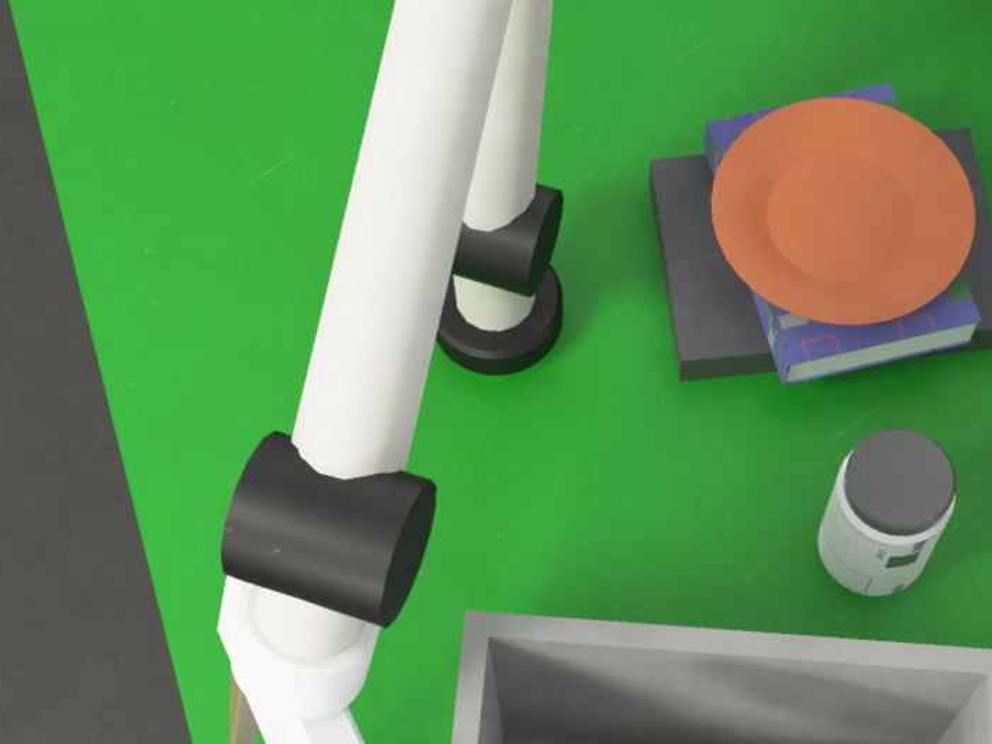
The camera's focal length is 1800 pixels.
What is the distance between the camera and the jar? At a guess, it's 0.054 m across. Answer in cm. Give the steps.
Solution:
Actual span ≈ 7.2 cm
Edge pixels: (834, 486), (938, 537)
Span in pixels = sqrt((938 - 834)^2 + (537 - 486)^2) = 116 px
Distance = focal length * actual span / span in pixels = 1800 * 7.2 / 116 = 111.7 cm
